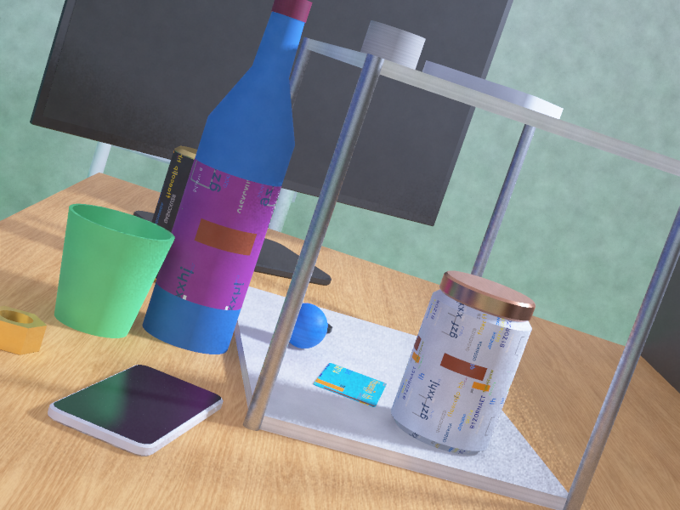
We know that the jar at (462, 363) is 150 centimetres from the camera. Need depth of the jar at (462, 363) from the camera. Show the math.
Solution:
Distance from the camera ≈ 150.0 cm (from the question)
So the depth is 150.0 cm.
